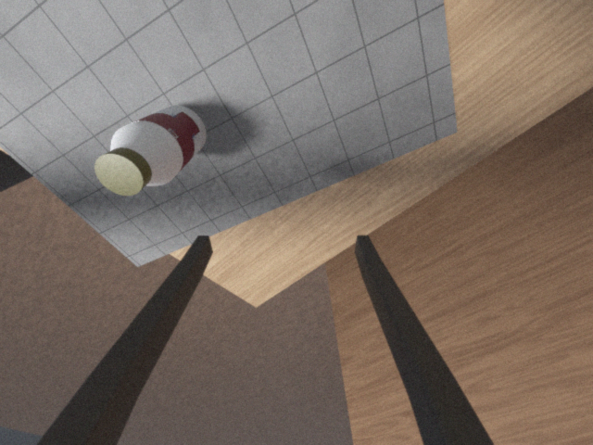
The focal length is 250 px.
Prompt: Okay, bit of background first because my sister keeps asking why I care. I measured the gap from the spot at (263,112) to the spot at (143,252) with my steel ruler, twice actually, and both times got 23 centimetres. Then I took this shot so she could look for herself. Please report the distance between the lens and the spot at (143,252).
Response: 31.4 centimetres

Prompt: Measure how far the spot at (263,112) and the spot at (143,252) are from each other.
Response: 23 centimetres

